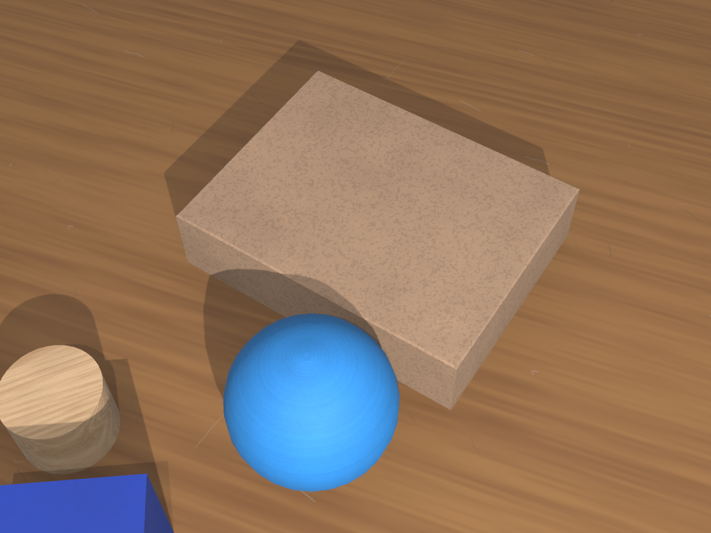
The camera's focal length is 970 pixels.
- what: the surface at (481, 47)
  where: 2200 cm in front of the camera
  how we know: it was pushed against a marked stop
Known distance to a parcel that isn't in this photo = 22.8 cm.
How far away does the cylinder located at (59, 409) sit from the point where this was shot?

37.1 cm

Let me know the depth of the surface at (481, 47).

I think there's been a mix-up: it looks like 53.2 cm, not 2200 cm.

